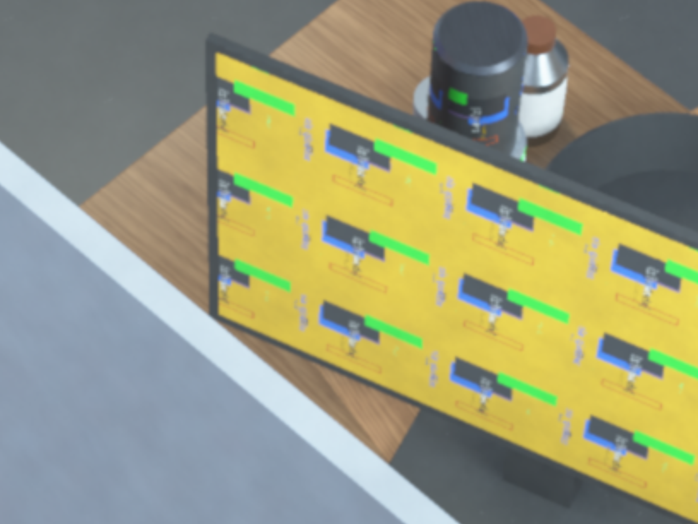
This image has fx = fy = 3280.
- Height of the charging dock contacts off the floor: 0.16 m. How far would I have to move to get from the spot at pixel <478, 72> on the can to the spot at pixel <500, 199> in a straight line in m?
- 0.13 m.
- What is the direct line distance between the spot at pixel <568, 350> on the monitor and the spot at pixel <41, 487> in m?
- 0.38 m.
